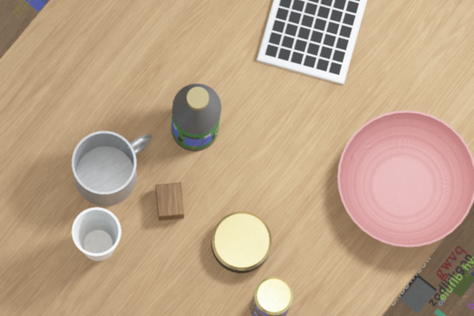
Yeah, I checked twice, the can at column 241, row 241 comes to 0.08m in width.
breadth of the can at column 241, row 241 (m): 0.08
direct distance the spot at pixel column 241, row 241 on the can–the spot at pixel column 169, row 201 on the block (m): 0.11
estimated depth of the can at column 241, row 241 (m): 2.91
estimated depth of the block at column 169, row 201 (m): 2.92
